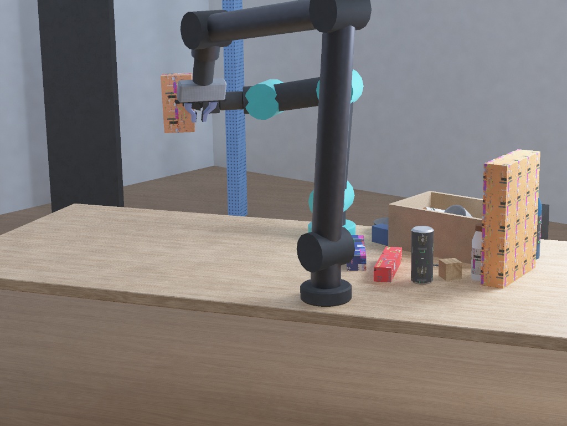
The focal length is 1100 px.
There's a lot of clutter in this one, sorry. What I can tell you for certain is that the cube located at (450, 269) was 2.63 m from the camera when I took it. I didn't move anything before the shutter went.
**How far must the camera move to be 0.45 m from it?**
2.18 m

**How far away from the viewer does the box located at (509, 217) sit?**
Approximately 2.55 m

